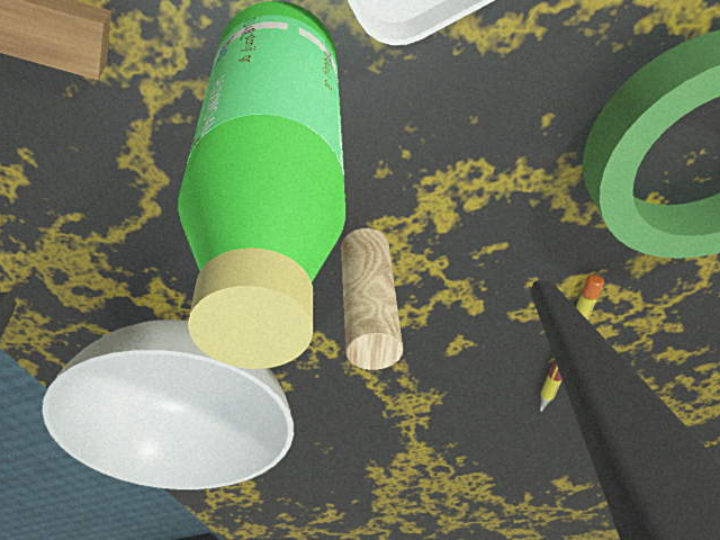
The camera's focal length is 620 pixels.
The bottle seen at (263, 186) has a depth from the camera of 16cm.
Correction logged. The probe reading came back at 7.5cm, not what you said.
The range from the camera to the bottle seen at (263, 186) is 7.5cm.
